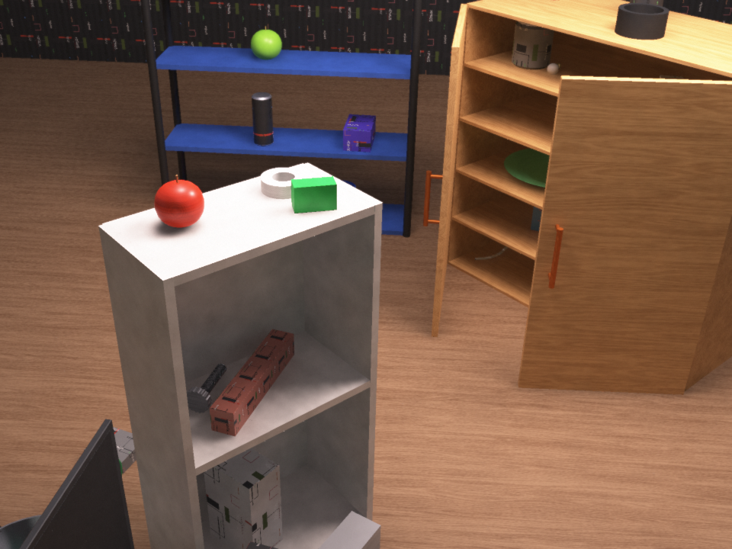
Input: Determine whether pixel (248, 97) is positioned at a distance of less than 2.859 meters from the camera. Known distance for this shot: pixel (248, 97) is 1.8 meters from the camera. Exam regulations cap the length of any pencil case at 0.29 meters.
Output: Yep
